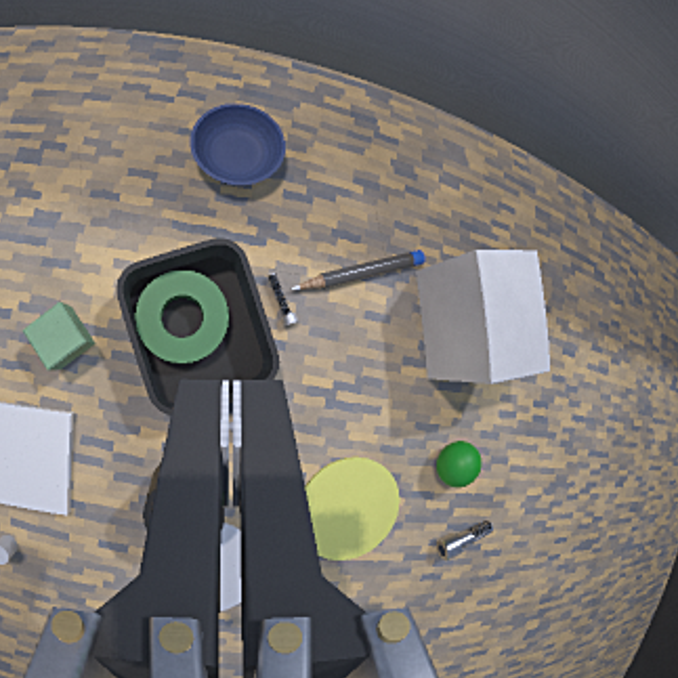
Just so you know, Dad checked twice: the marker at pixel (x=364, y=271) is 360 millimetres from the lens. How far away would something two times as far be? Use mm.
That would be 720 millimetres.
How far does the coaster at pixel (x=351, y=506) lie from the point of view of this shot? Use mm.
That's 358 millimetres.
